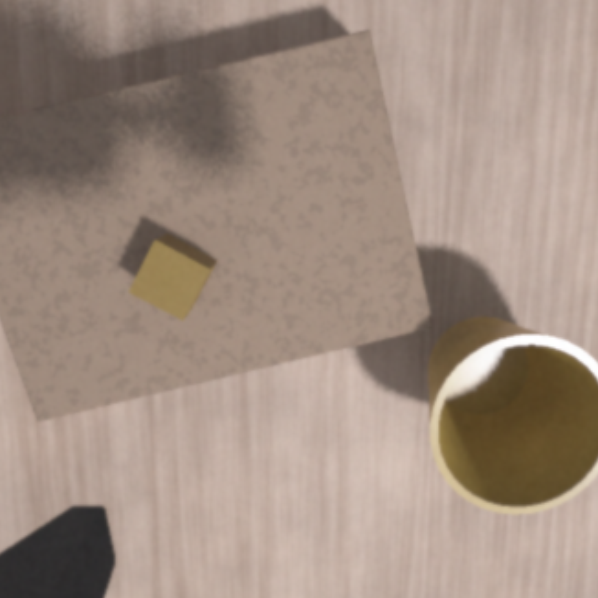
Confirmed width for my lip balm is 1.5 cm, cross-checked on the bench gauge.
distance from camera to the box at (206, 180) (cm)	29
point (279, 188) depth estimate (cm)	29
